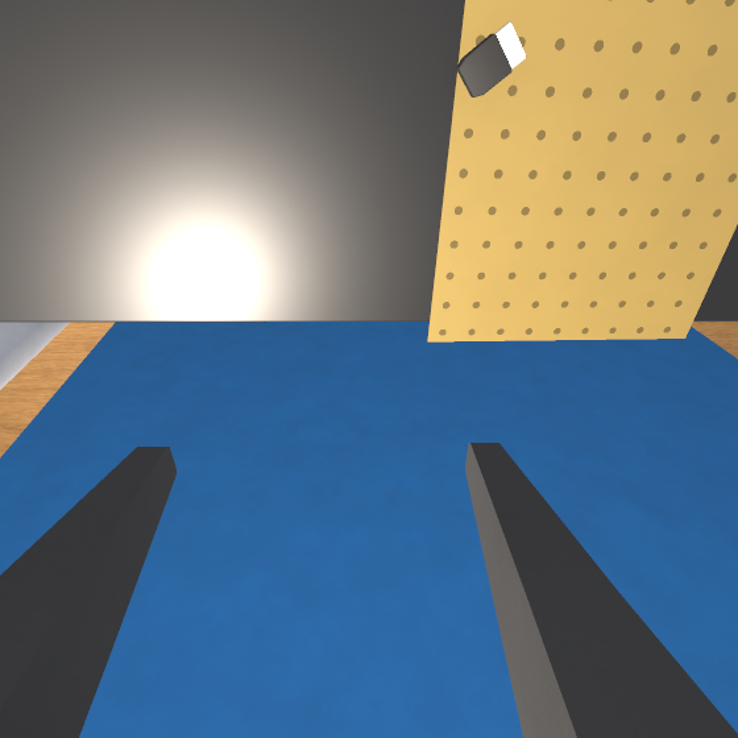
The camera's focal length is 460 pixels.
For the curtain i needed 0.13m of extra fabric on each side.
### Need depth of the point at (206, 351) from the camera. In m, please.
0.961

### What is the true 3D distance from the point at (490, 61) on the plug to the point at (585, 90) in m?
0.076

